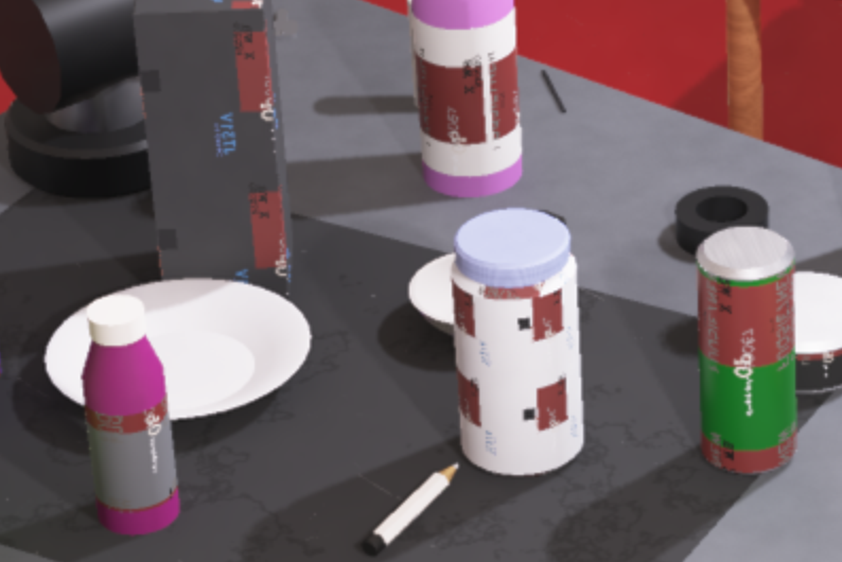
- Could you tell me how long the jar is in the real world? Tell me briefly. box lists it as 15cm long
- Based on your figure, 15cm.
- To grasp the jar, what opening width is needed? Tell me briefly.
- 7cm wide.
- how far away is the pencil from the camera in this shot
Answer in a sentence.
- The depth is 211cm.
